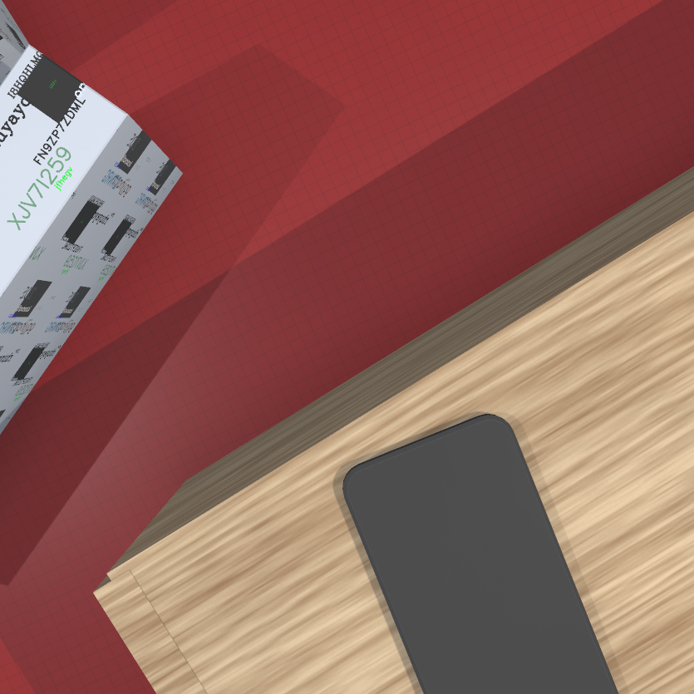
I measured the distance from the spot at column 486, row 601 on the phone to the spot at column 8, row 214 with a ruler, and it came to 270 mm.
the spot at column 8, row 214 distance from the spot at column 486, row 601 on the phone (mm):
270
